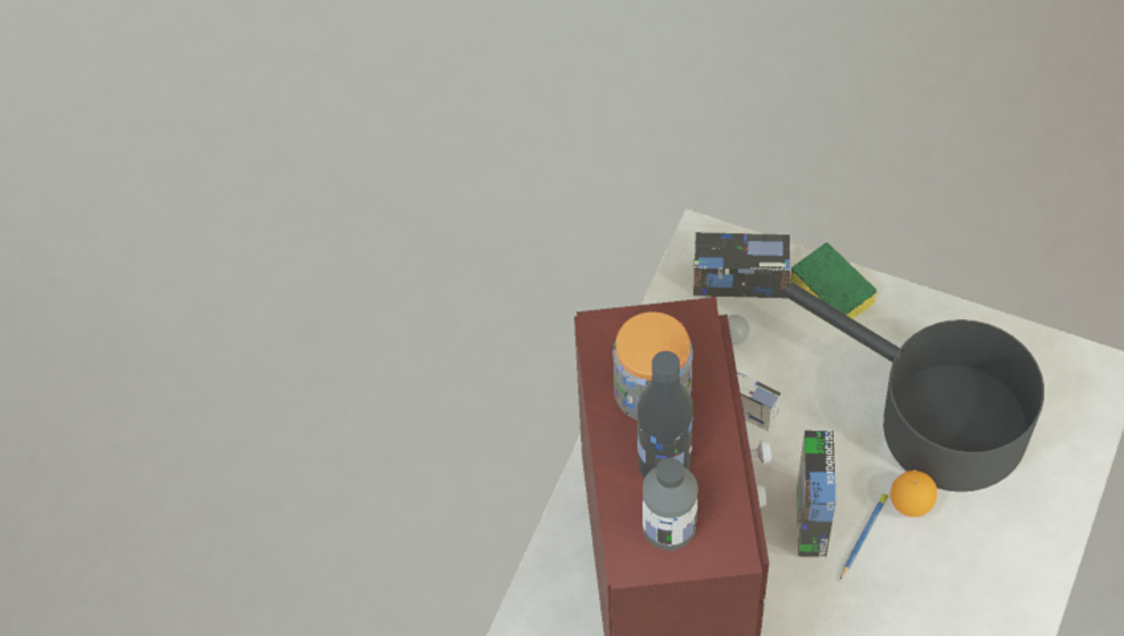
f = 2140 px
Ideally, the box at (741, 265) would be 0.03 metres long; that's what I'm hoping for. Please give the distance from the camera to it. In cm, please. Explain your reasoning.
Actual span ~ 12.8 cm
Endpoints: (695, 264), (789, 266)
Span in pixels = sqrt((789 - 695)**2 + (266 - 264)**2) = 94 px
Depth = focal length * actual span / span in pixels = 2140 * 12.8 / 94 = 291.4 cm
